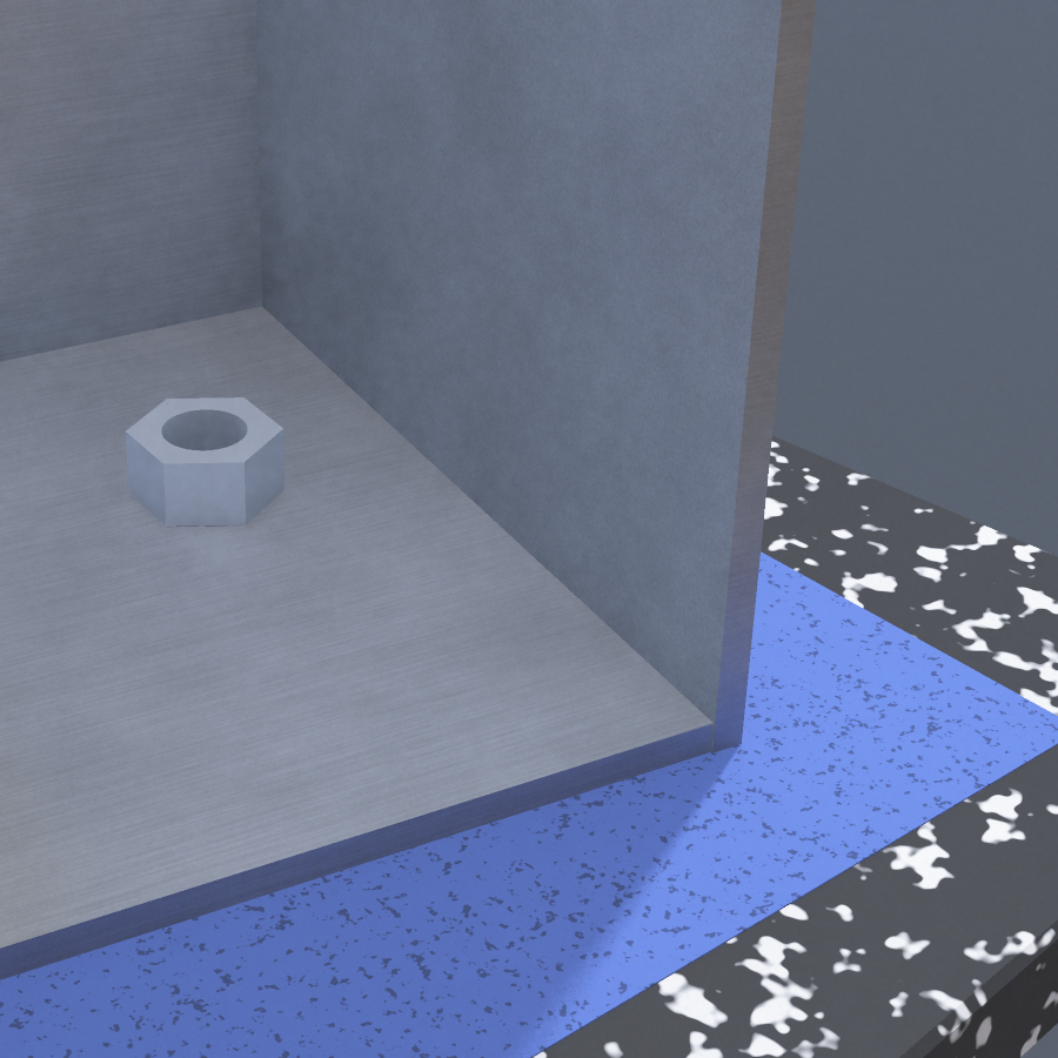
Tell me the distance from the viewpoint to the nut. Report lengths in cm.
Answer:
56 centimetres
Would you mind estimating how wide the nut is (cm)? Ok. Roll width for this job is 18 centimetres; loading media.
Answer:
4 centimetres
